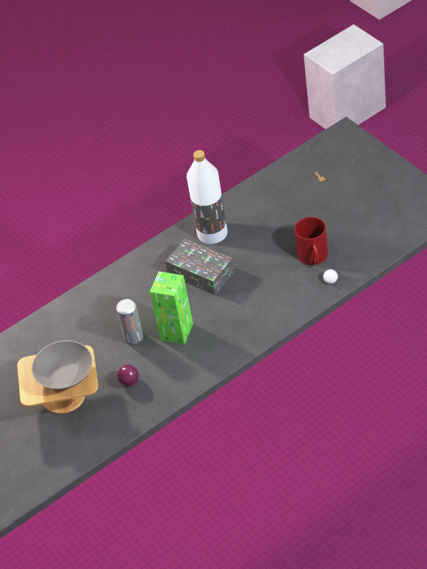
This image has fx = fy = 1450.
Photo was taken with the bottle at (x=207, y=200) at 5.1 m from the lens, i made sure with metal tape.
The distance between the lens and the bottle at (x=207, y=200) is 5.1 m.
